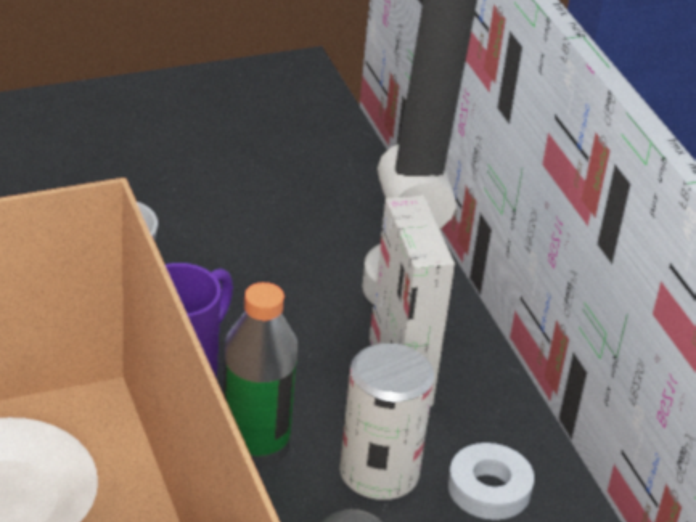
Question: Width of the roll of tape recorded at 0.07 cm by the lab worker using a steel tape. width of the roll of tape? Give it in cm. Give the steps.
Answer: 0.07 cm can't be right, so I'll go by the picture.
Distance ≈ 142.6 cm
Edges: (449, 481), (532, 481)
Span in the image = 532 - 449 = 83 px
Focal length ≈ 1730 px
Actual span = distance × span in the image / focal length = 142.6 × 83 / 1730 = 6.8 cm
